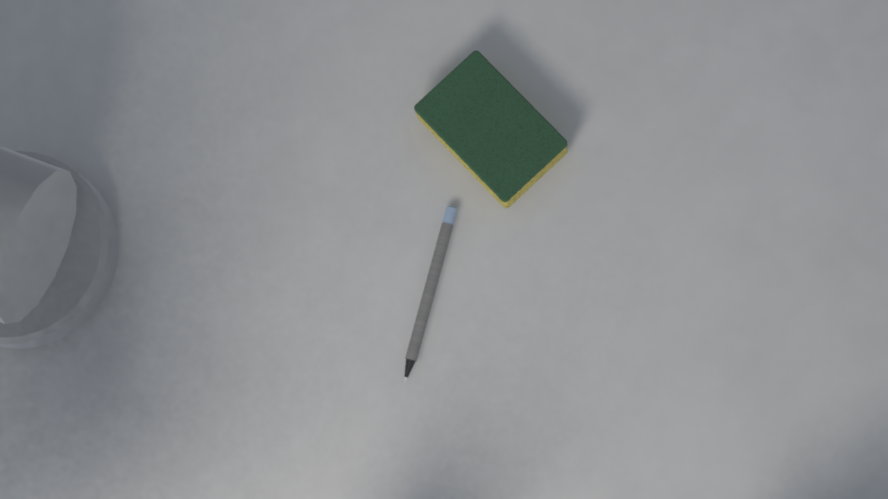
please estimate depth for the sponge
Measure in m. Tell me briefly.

Around 1.2 meters.

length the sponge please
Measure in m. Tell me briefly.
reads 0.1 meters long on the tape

0.1 meters end to end.

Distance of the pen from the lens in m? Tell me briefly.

The camera is 1.3 meters from the pen.

